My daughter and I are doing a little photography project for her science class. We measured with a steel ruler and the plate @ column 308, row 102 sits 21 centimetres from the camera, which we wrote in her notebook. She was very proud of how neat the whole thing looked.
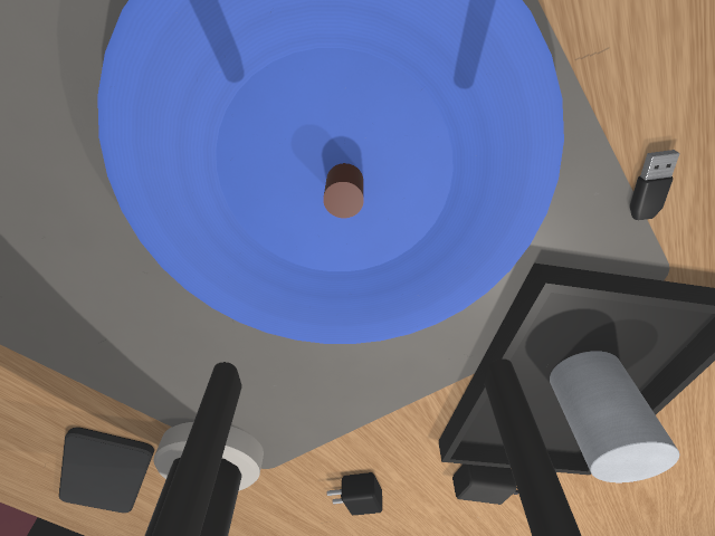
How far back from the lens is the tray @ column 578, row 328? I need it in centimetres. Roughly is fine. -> 31 centimetres
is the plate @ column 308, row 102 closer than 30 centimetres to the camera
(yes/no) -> yes
